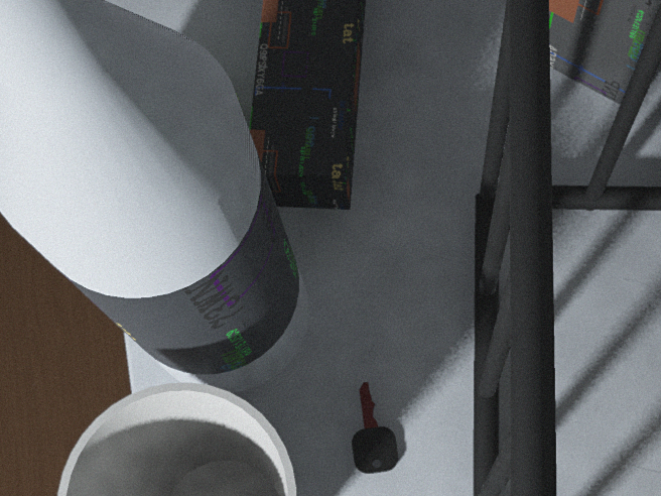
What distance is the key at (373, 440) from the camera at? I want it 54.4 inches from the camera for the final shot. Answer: I'd estimate 17.7 inches.
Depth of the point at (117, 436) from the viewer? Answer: The point at (117, 436) sits about 15.1 inches away.
